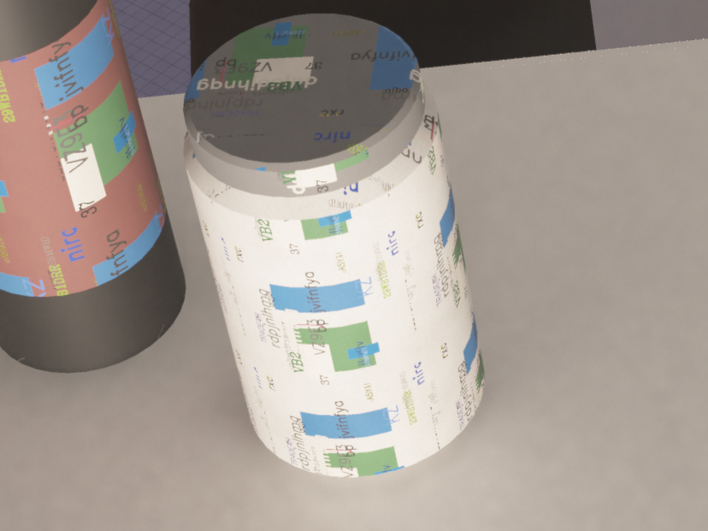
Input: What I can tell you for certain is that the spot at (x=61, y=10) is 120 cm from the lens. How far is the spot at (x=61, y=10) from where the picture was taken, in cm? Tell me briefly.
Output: That's 120 centimetres.
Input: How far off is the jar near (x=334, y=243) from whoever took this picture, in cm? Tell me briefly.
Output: The camera is 115.2 centimetres from the jar near (x=334, y=243).
